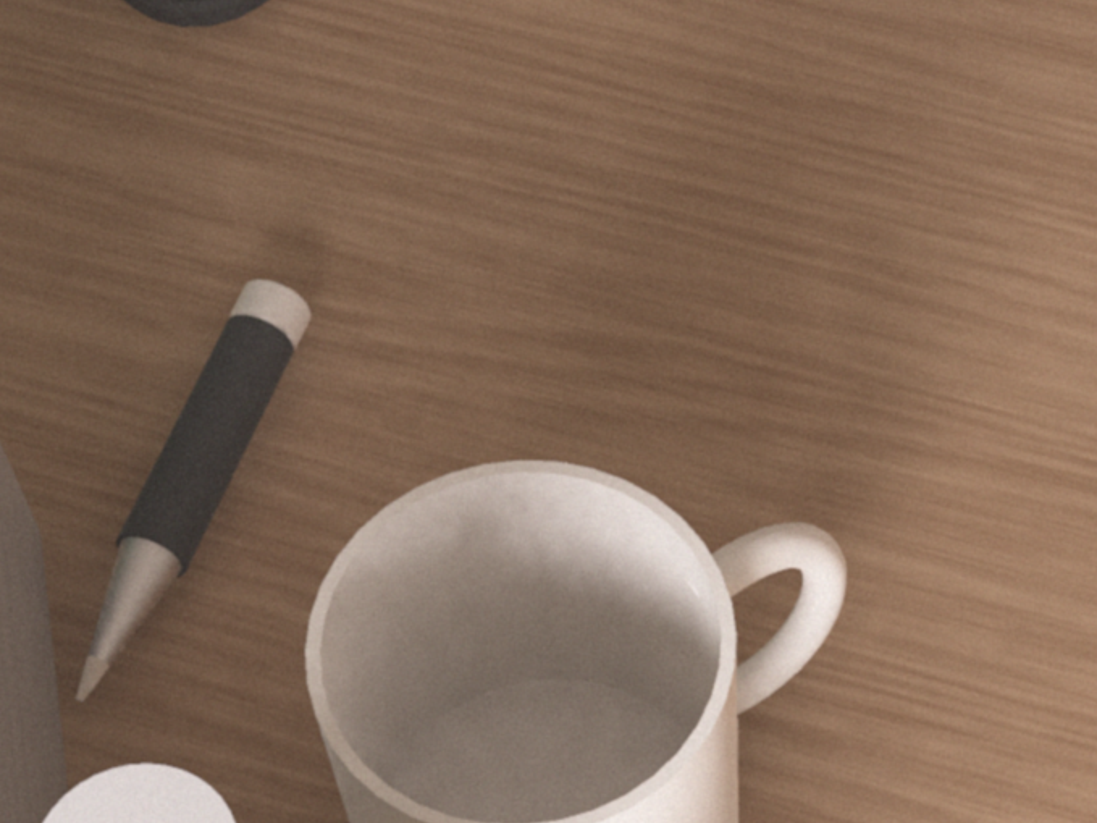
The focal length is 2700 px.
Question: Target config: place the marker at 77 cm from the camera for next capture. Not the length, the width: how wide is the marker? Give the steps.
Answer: Distance from the camera ≈ 67.4 cm
Edges: (149, 477), (216, 510)
Size in pixels = √((216 - 149)² + (510 - 477)²) = 75 px
True size = distance from the camera × size in pixels / focal length = 67.4 × 75 / 2700 = 1.9 cm
